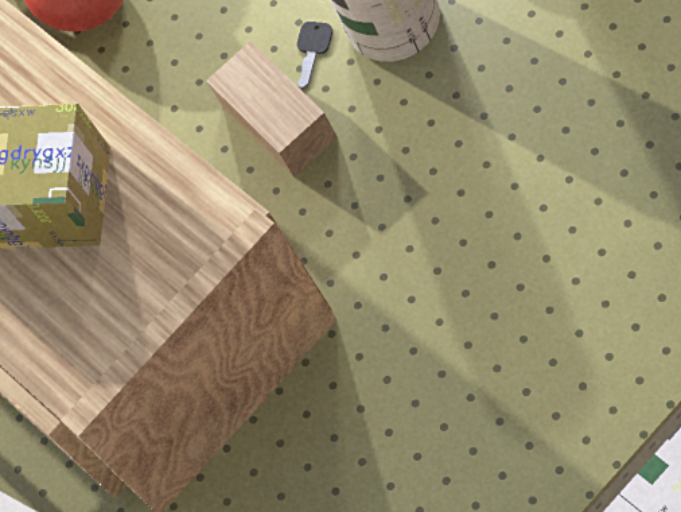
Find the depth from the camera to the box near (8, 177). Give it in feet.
5.1
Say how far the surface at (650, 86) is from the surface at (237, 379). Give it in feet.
1.1
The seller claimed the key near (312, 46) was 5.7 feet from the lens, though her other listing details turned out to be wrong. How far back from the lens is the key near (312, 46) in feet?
5.9
